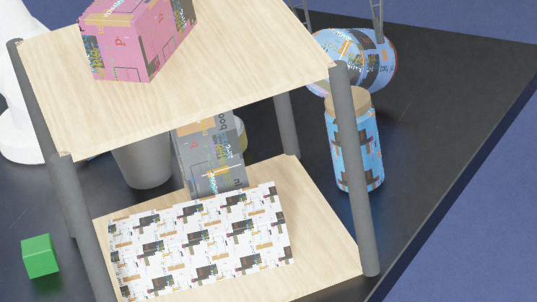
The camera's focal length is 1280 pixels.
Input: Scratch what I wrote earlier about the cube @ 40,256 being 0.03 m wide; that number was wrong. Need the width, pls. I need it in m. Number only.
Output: 0.04
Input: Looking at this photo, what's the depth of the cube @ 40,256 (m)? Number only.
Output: 1.52
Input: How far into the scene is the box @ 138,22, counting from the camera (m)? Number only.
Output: 1.3
